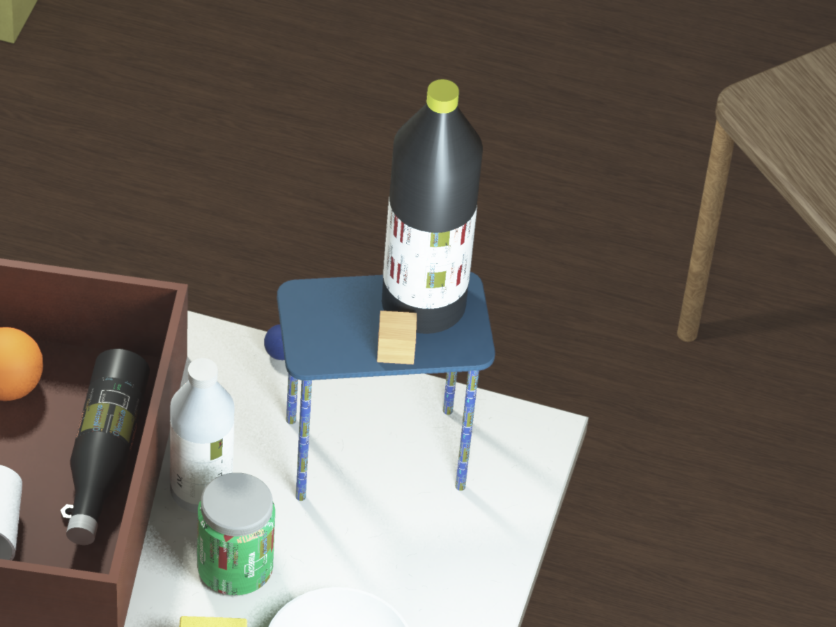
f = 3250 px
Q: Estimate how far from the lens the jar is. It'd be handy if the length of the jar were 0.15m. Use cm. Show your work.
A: Actual size: about 13.3 cm
Edges: (236, 472), (236, 595)
Size in the image = 595 - 472 = 123 px
Depth = focal length * actual size / size in the image = 3250 * 13.3 / 123 = 351.4 cm
